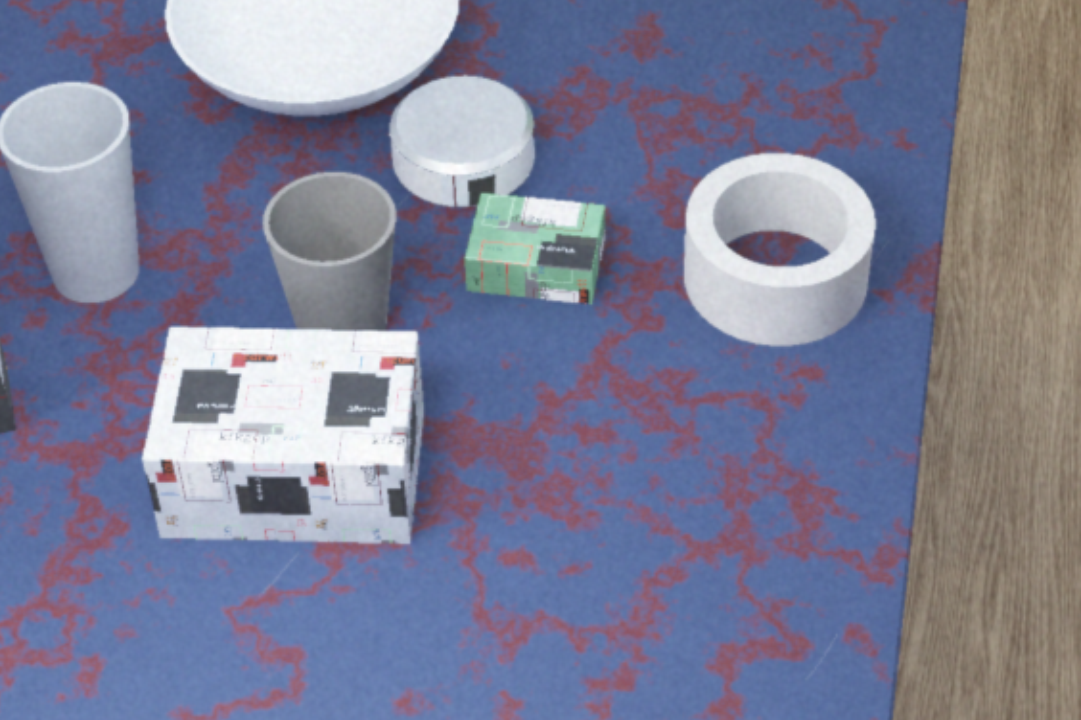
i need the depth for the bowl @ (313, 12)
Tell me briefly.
Depth: 1.47m.
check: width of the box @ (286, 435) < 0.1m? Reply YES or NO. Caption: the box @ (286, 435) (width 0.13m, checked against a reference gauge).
NO
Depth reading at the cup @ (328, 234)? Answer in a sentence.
The camera is 1.21m from the cup @ (328, 234).
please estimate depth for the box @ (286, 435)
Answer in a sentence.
That's 1.09m.
